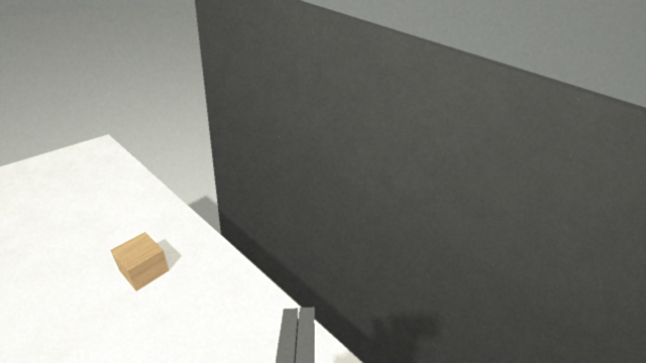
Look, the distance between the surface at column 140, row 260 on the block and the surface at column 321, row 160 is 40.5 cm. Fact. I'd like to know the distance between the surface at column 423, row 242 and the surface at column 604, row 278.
I get 26.9 cm.

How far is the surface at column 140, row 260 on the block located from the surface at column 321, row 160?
40.5 cm, going by the figure you gave.

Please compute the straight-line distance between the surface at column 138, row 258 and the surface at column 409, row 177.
45.5 cm

